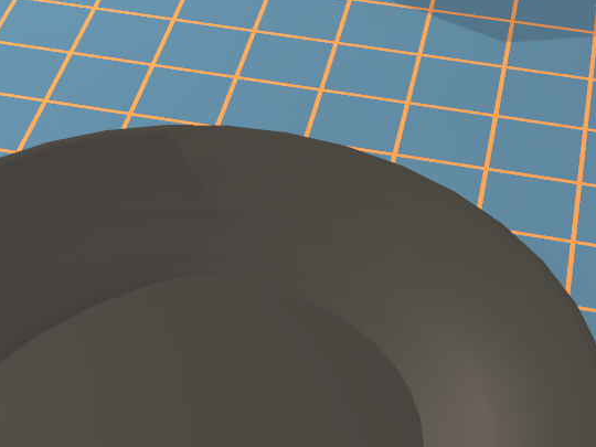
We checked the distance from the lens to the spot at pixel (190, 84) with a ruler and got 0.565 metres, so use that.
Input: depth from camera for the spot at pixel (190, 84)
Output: 0.565 metres
